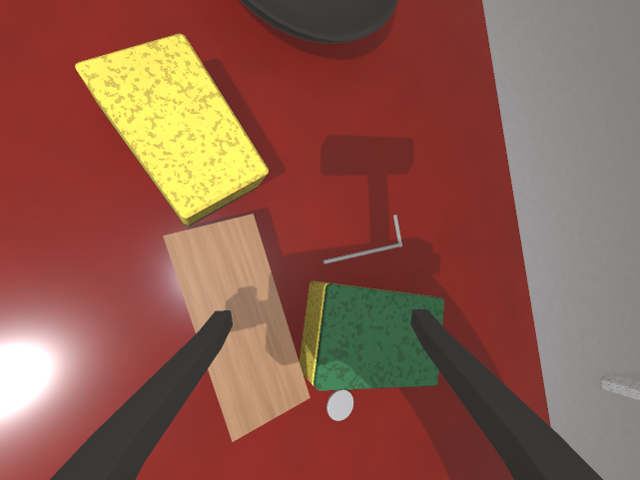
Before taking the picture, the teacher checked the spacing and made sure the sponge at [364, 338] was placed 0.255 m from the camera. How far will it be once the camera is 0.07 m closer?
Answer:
0.185 m
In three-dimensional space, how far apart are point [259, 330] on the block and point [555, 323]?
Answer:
around 3.277 m
